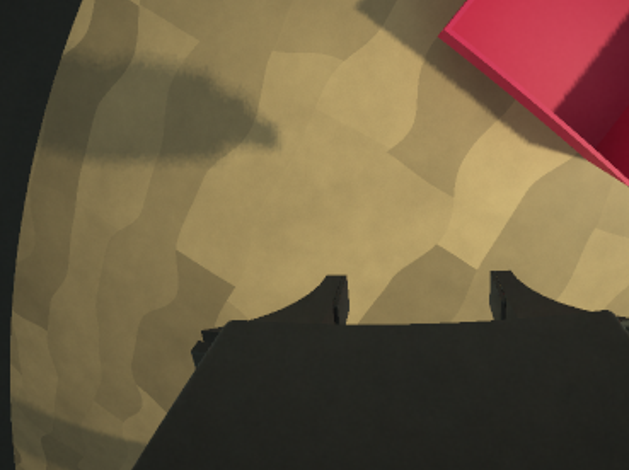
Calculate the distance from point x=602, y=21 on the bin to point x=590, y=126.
0.071 m
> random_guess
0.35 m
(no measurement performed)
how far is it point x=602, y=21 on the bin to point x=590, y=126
0.071 m
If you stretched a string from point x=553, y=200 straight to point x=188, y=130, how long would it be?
0.258 m
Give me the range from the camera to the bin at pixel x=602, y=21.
0.234 m
